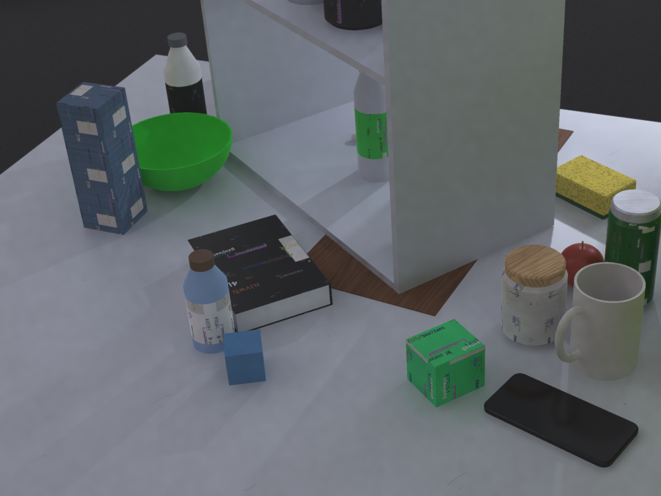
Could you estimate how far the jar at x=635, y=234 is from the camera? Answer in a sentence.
The jar at x=635, y=234 sits 1.37 m from the camera.
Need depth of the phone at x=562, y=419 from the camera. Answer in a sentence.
The depth at the phone at x=562, y=419 is 1.26 m.
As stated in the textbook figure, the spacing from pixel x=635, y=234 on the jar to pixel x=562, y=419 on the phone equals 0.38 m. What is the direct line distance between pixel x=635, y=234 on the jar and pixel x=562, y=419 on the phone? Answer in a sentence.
A string stretched from pixel x=635, y=234 on the jar to pixel x=562, y=419 on the phone would measure 0.38 m.
